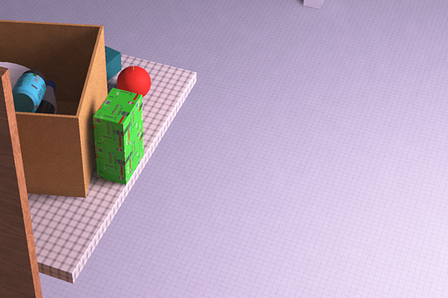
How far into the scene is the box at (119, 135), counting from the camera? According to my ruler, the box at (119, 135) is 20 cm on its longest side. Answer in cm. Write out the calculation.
Actual span ≈ 20.0 cm (from the question)
Edges: (117, 88), (120, 182)
Apparent span = √((120 - 117)² + (182 - 88)²) = 94 px
Focal length ≈ 960 px
Depth = focal length × actual span / apparent span = 960 × 20.0 / 94 = 204.3 cm
